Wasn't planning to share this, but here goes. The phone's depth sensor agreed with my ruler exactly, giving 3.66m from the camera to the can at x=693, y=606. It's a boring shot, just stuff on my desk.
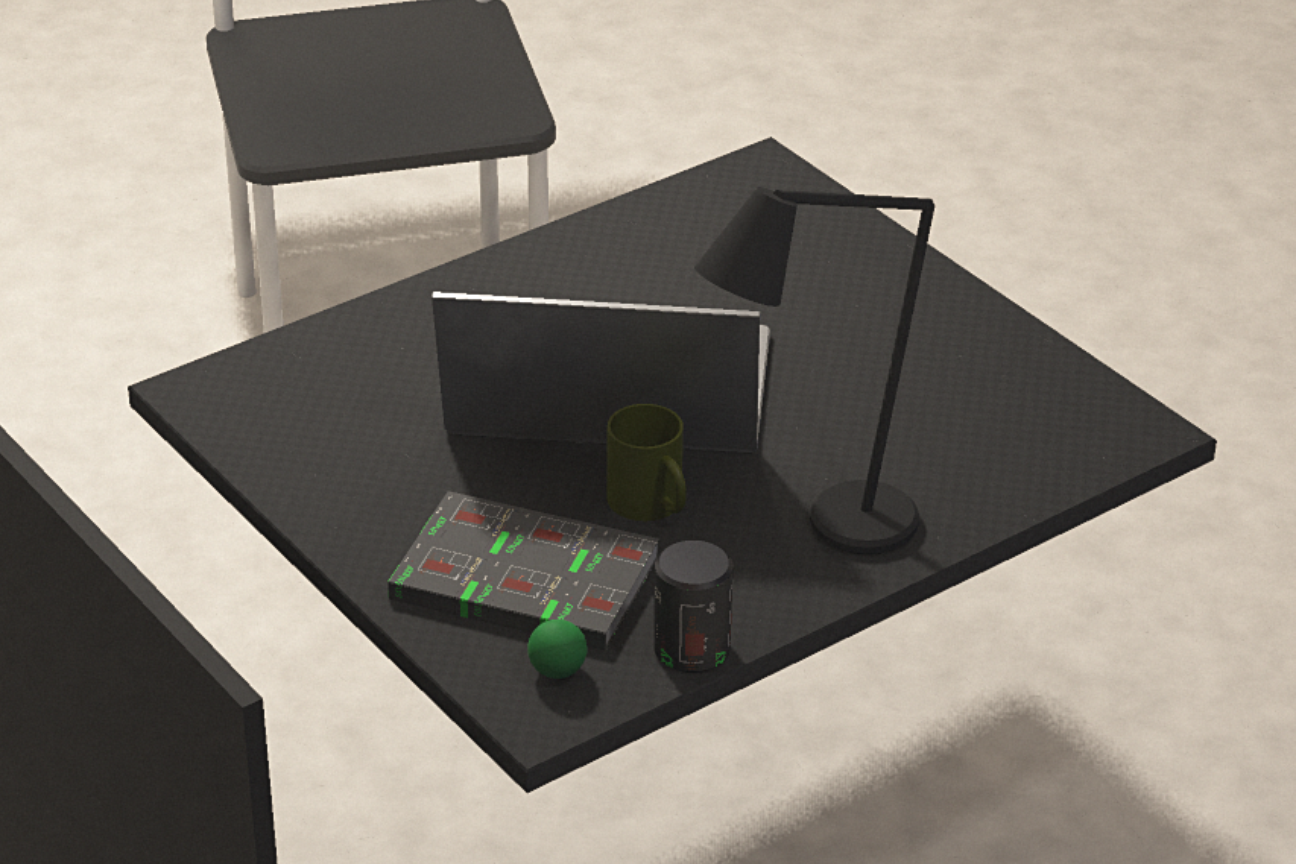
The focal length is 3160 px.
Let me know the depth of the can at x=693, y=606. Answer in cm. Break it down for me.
Distance from the camera ~ 366.0 cm (from the question)
No estimate is needed, so the answer is 366.0 cm.
